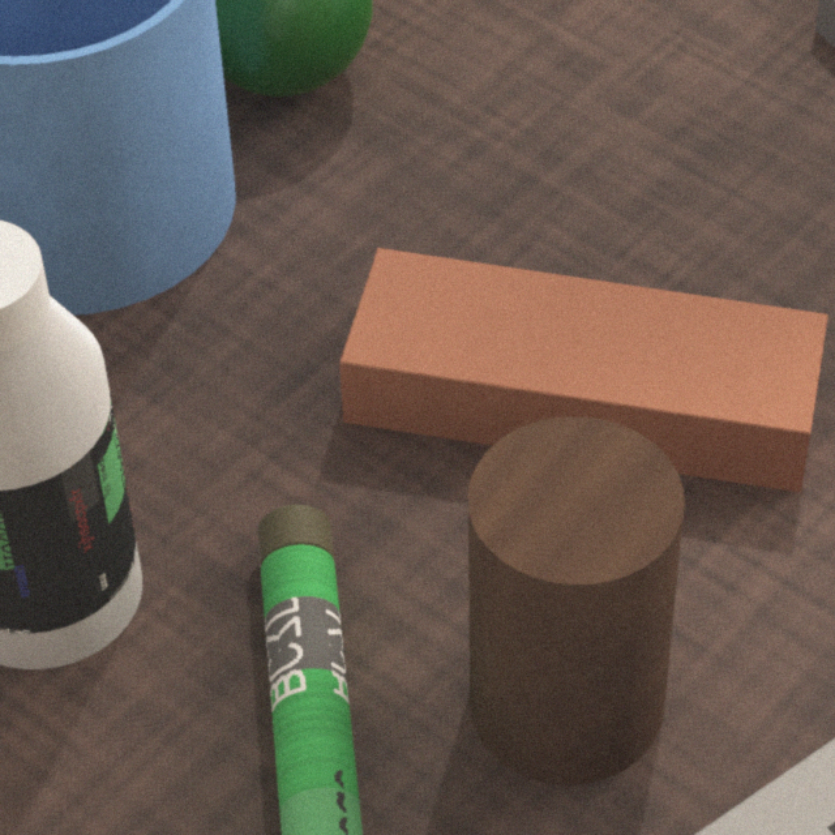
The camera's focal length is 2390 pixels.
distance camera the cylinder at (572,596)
0.52 m

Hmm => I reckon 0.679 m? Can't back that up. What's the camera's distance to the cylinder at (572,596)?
0.52 m

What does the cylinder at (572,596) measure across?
0.047 m

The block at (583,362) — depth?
0.634 m

